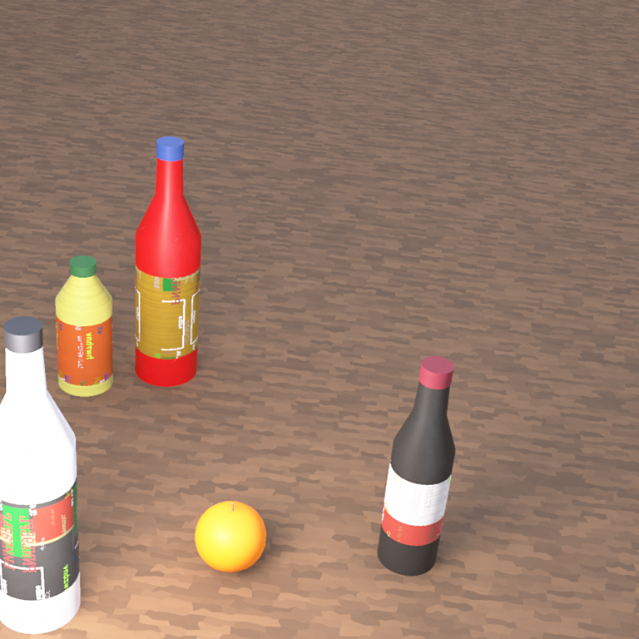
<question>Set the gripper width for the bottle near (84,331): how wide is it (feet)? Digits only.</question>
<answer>0.2</answer>
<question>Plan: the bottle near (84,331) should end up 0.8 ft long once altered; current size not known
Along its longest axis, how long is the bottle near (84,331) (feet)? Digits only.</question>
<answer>0.6</answer>
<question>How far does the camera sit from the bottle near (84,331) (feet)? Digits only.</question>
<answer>4.3</answer>
